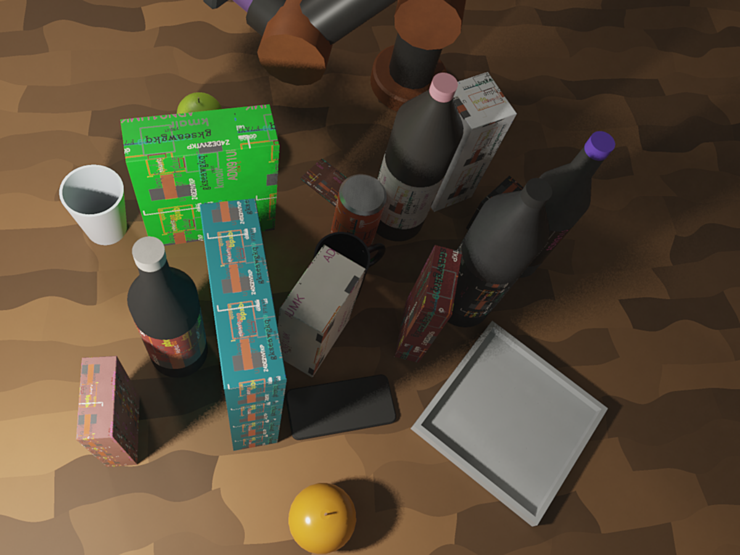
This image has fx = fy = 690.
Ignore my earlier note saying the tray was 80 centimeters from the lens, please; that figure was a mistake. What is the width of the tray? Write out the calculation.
Distance from the camera ≈ 94.1 cm
Edges: (449, 376), (571, 468)
Size in pixels = √((571 - 449)² + (468 - 376)²) = 153 px
Actual size = distance from the camera × size in pixels / focal length = 94.1 × 153 / 690 = 20.9 cm
